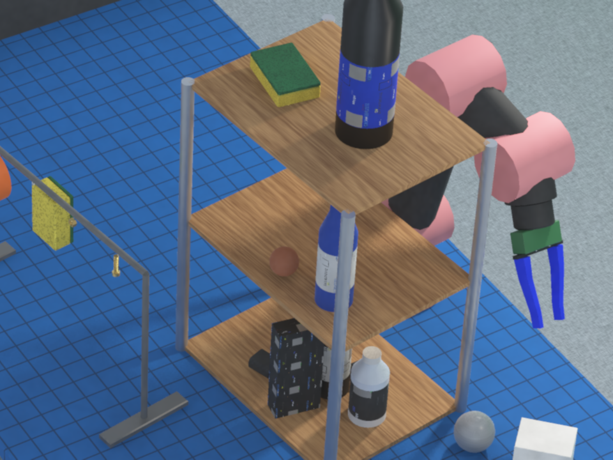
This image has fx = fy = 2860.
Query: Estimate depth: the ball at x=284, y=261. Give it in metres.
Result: around 4.44 meters
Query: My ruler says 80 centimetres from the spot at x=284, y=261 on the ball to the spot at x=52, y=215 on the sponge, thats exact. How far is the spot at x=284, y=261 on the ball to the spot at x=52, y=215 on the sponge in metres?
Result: 0.8 meters
